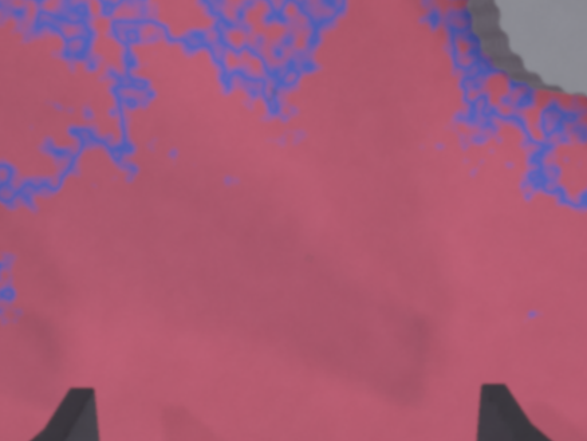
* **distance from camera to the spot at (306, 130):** 12 centimeters.
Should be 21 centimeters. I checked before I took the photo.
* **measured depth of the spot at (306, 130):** 21 centimeters.
